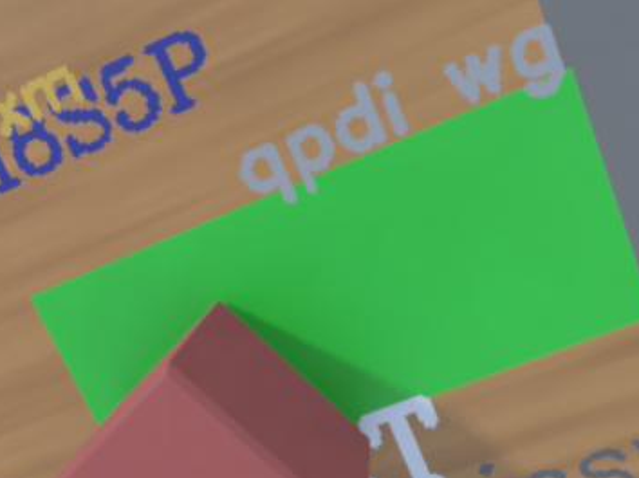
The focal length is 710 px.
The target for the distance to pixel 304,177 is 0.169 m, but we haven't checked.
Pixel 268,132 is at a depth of 0.155 m.
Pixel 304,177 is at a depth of 0.156 m.
